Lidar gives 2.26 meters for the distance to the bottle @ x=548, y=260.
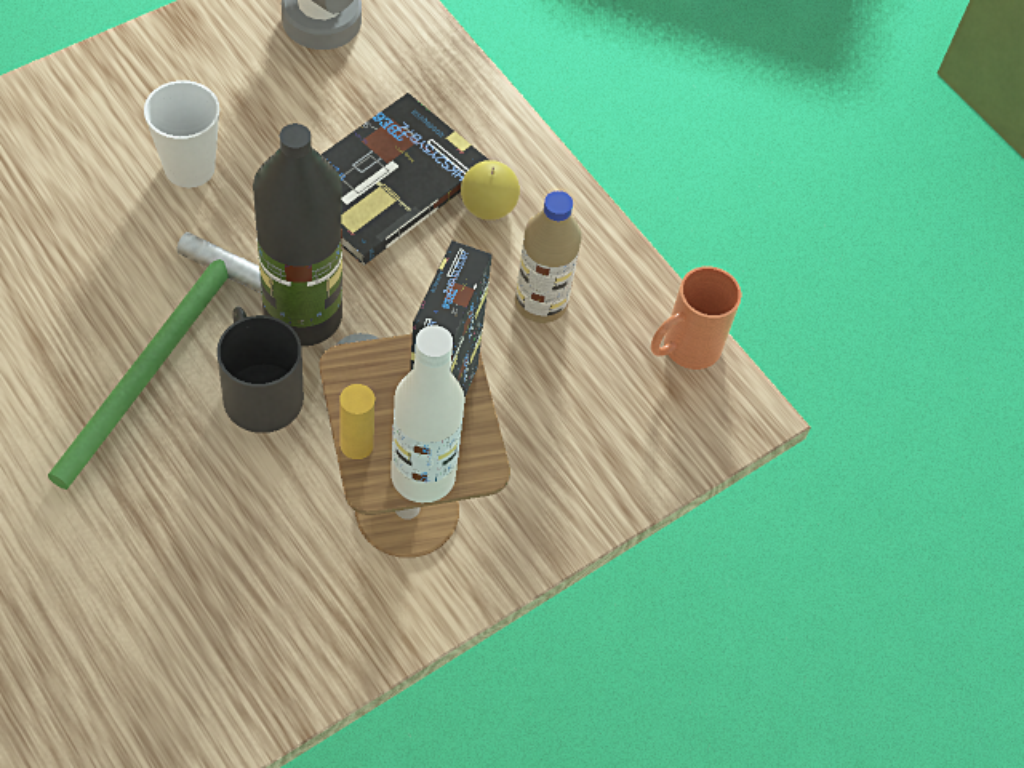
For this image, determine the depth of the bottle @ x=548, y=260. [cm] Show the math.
Distance from the camera ≈ 226.0 cm (from the question)
So the depth is 226.0 cm.
